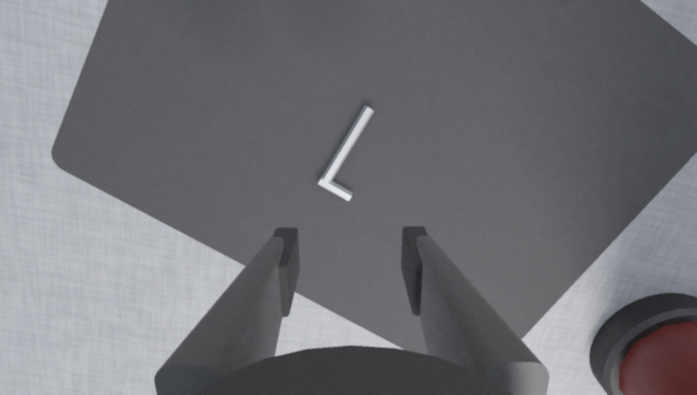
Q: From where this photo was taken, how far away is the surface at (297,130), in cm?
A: 23.7
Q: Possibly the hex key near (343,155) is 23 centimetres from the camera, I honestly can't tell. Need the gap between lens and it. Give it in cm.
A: 23.7
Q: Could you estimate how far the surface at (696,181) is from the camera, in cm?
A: 24.6
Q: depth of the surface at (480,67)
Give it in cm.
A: 22.5
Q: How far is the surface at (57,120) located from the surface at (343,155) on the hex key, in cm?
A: 16.5
